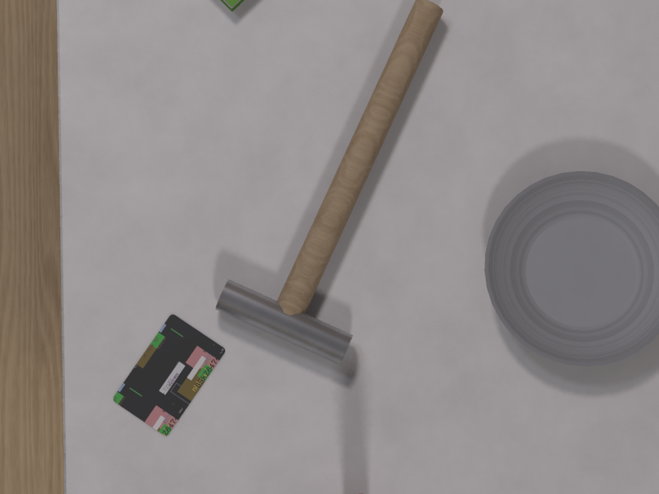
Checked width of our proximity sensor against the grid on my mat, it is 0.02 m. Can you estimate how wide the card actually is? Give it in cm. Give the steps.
Depth ≈ 231.6 cm
Edges: (142, 356), (196, 393)
Size in the image = √((196 − 142)² + (393 − 356)²) = 65 px
Focal length ≈ 2860 px
Real size = depth × size in the image ÷ focal length = 231.6 × 65 ÷ 2860 = 5.3 cm
